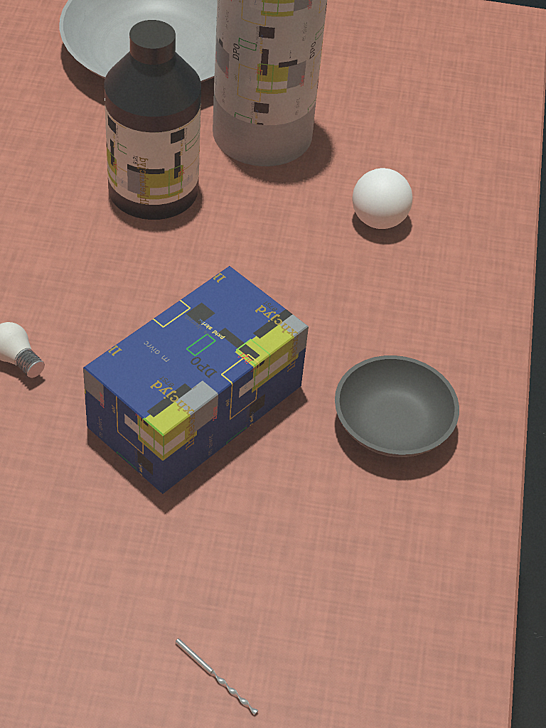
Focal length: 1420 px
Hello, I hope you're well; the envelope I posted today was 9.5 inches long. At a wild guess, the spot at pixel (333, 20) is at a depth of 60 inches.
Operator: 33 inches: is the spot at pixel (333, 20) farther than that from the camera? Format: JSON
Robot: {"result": true}
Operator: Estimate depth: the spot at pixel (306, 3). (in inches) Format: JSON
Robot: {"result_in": 37}
